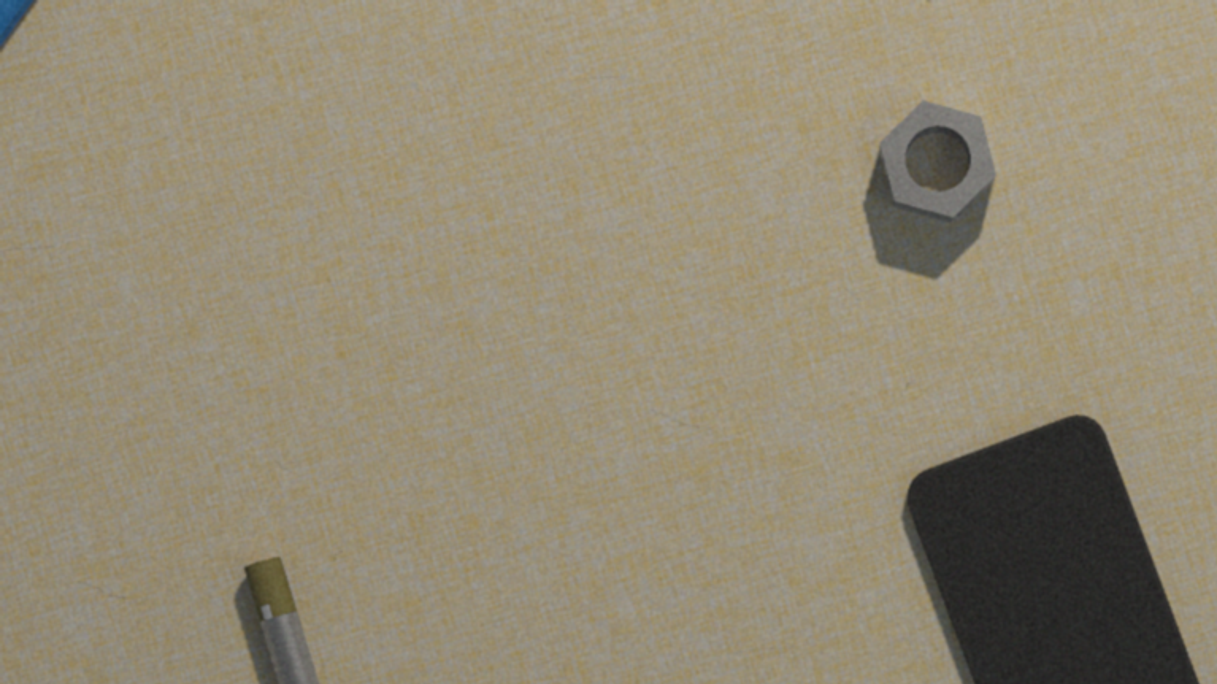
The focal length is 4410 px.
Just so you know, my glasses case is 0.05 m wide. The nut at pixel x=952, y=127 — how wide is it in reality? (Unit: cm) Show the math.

Distance from the camera: about 161.7 cm
Opposite edges: (894, 204), (980, 118)
Apparent span = sqrt((980 - 894)^2 + (204 - 118)^2) = 122 px
Actual span = distance from the camera * apparent span / focal length = 161.7 * 122 / 4410 = 4.5 cm
